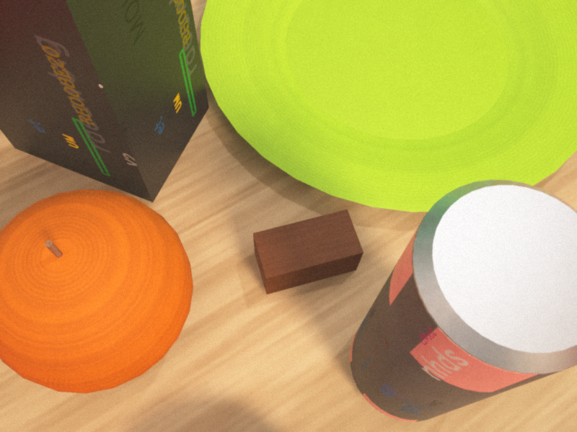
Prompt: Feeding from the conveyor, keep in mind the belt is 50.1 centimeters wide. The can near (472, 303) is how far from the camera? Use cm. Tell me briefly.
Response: Approximately 13.2 centimeters.

